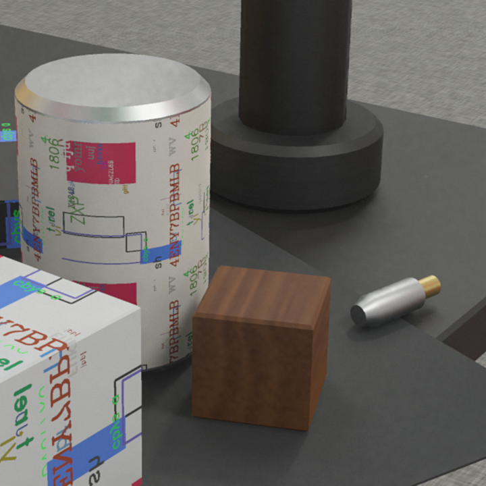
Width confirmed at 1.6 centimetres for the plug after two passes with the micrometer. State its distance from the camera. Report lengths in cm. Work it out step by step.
Real size ≈ 1.6 cm (your figure)
Opposite edges: (389, 284), (401, 315)
Apparent size = √((401 - 389)² + (315 - 284)²) = 33 px
Focal length ≈ 1500 px
Distance = focal length × real size / apparent size = 1500 × 1.6 / 33 = 72.7 cm
